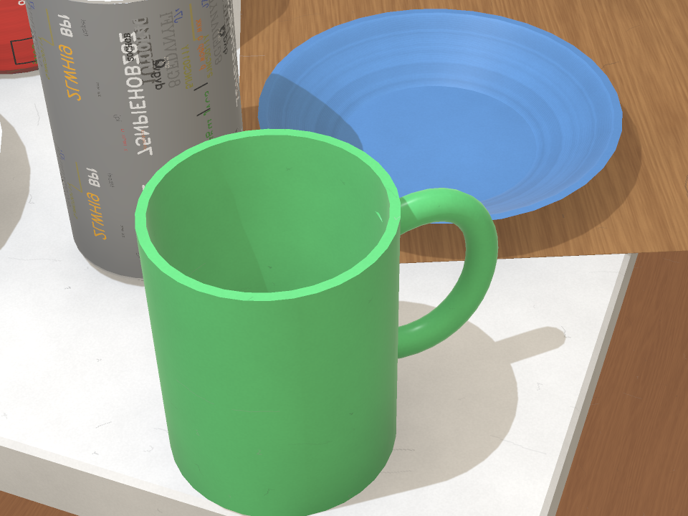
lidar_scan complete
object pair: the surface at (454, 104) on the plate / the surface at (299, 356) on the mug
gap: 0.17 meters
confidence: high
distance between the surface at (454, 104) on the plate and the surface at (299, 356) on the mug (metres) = 0.17
